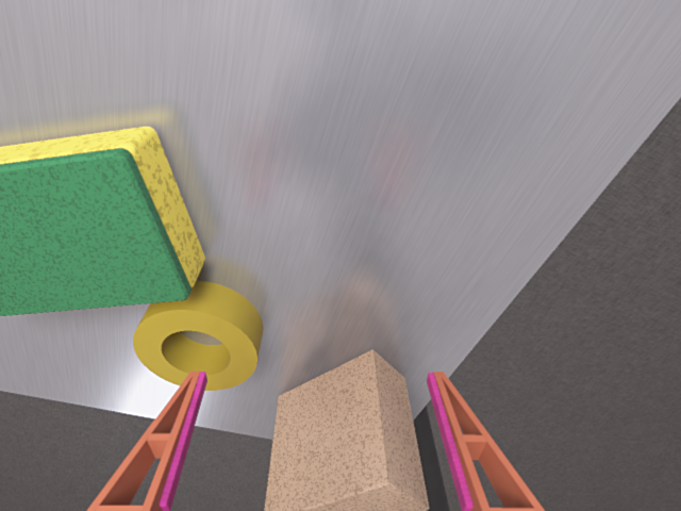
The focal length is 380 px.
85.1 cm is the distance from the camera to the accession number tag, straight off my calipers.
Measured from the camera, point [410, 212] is 15.2 cm away.
